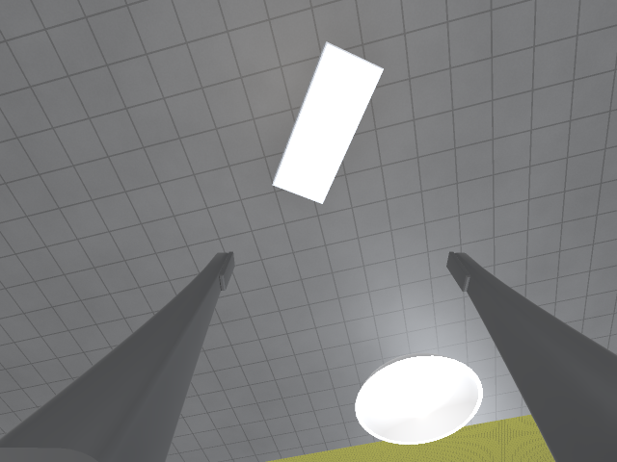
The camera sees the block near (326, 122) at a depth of 169 millimetres.
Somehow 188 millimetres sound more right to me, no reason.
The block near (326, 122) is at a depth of 169 millimetres.
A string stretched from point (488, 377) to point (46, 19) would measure 359 millimetres.
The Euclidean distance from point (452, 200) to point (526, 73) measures 74 millimetres.
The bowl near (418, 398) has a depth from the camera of 272 millimetres.
